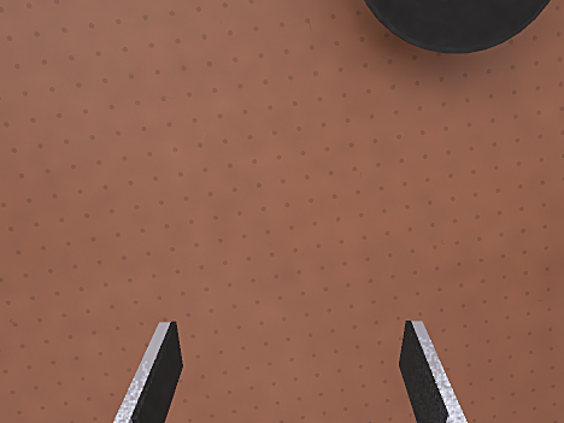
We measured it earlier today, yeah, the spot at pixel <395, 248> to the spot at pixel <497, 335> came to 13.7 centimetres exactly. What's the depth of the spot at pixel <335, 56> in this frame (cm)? The depth is 29 centimetres.
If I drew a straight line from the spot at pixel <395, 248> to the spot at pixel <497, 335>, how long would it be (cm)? The answer is 13.7 centimetres.
